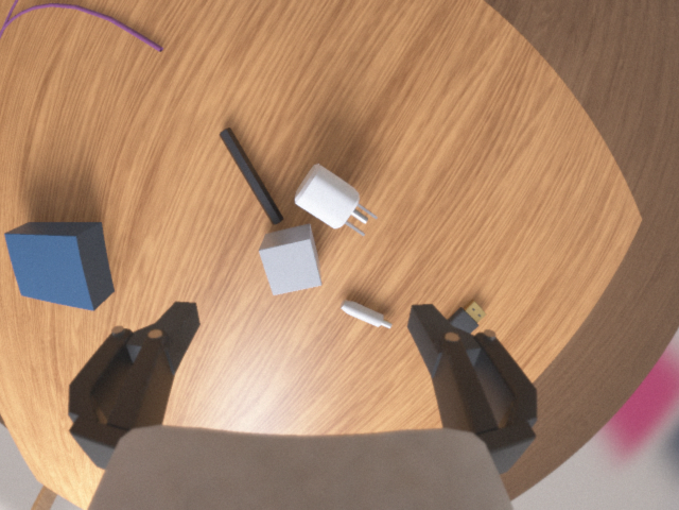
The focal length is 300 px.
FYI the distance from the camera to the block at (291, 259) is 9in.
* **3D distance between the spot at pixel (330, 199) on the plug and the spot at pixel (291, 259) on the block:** 2in
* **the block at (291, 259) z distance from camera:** 9in
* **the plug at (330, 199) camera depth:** 8in
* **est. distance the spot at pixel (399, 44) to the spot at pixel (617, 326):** 132in
